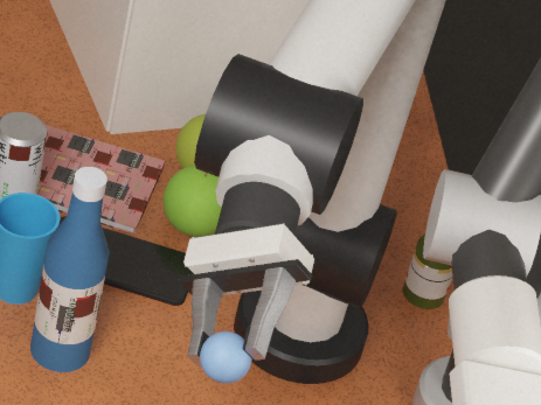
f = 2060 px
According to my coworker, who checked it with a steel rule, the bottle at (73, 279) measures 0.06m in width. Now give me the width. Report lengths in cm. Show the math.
Physical size ≈ 6.0 cm, as given
Answer: 6.0 cm
